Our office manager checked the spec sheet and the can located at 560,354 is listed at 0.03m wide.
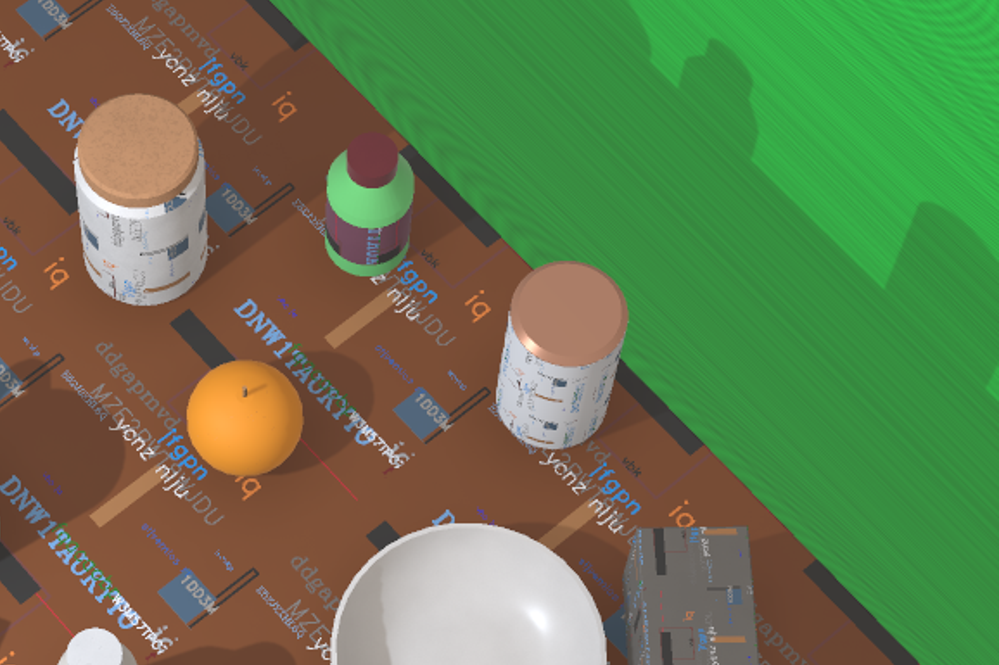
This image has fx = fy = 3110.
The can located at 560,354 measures 0.03m across.
